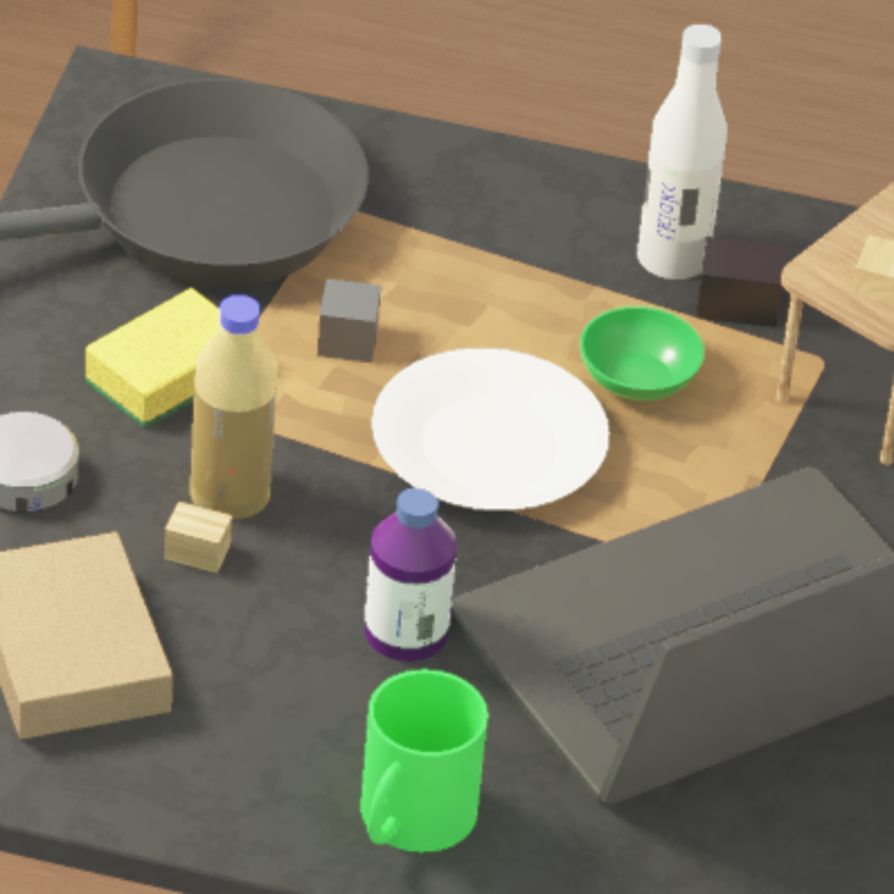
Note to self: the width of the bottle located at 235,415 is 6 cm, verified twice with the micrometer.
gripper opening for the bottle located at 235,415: 6 cm
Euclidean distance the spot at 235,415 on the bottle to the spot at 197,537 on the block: 10 cm
